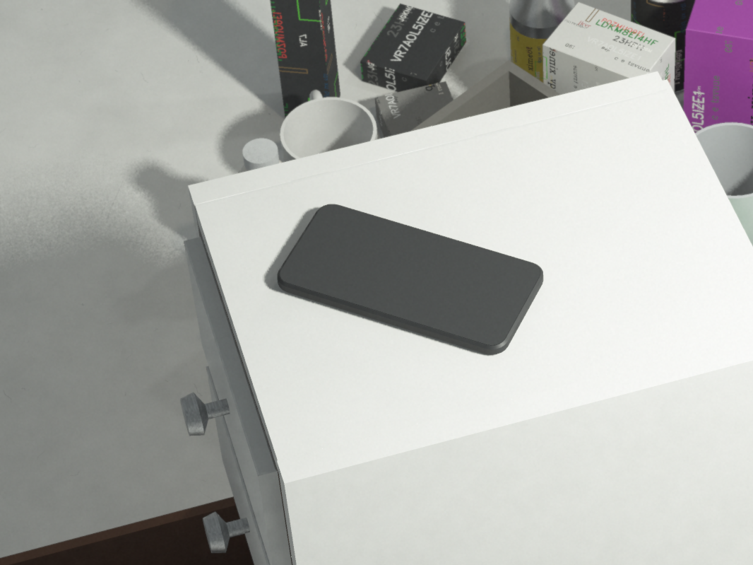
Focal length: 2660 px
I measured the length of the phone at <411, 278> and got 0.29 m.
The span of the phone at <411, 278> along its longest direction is 0.29 m.
